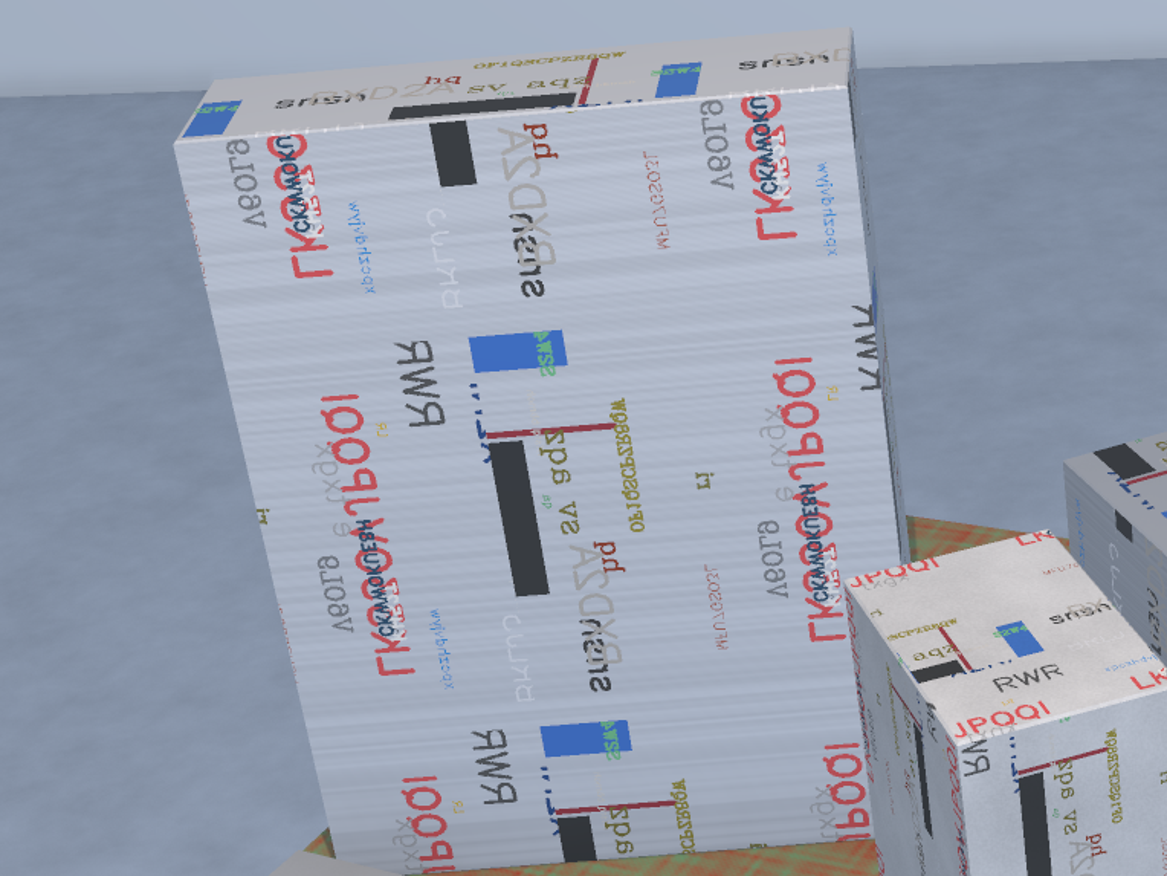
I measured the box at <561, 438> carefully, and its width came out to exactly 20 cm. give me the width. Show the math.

Physical size = 20.0 cm (as stated)
No estimate is needed, so the answer is 20.0 cm.
